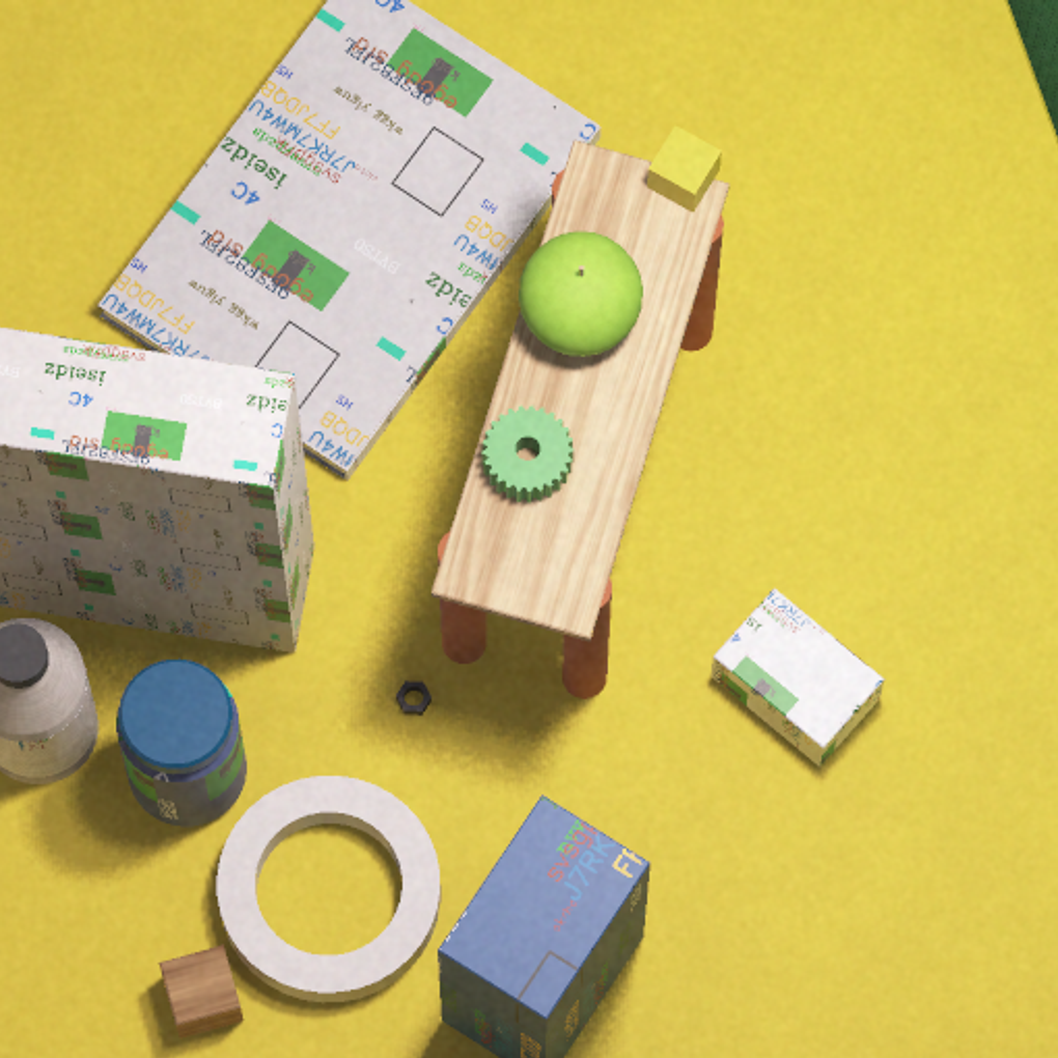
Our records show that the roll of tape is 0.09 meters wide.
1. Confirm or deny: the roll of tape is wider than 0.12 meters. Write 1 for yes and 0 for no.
0
